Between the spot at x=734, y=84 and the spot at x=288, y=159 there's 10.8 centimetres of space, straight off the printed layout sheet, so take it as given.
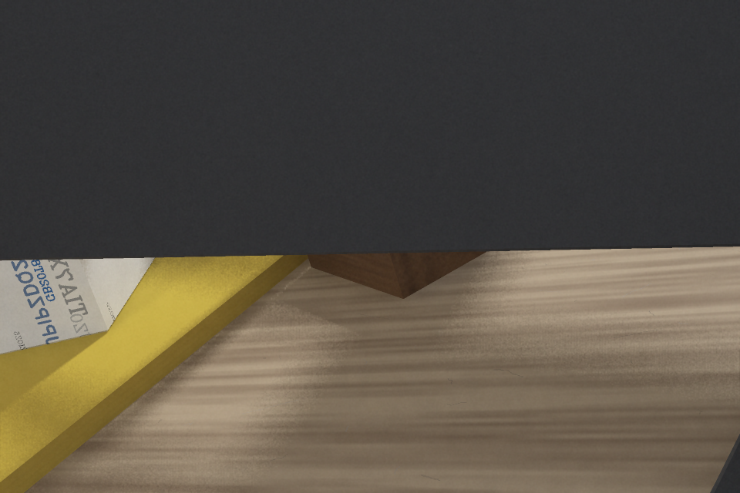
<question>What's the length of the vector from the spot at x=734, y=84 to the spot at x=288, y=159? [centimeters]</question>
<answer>10.8 centimetres</answer>
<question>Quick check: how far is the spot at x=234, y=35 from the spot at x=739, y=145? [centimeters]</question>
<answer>about 11.6 centimetres</answer>
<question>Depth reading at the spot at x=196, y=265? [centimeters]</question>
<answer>about 56.6 centimetres</answer>
